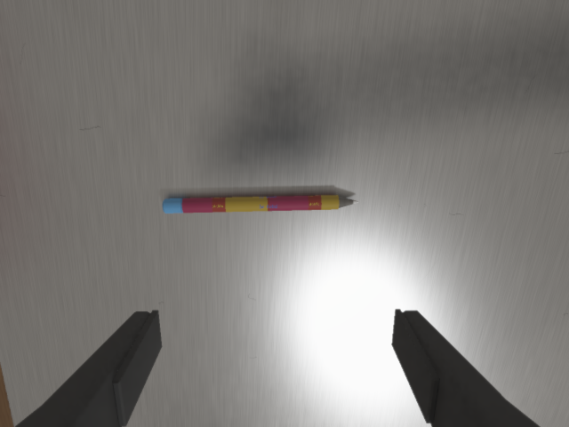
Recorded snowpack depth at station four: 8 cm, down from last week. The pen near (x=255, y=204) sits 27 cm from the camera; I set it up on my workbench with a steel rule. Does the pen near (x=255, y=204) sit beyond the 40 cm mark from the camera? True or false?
false
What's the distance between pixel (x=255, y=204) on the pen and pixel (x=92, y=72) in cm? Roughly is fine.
13 cm
